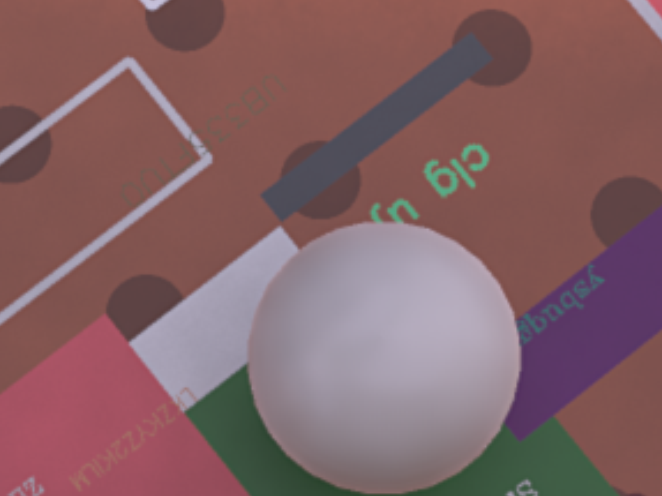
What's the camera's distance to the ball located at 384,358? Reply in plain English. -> About 70 cm.
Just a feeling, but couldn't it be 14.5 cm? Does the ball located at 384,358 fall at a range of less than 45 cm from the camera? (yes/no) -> no
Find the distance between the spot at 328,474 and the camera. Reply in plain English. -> The depth is 71.8 cm.
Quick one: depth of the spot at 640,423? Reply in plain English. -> Roughly 75.5 cm.
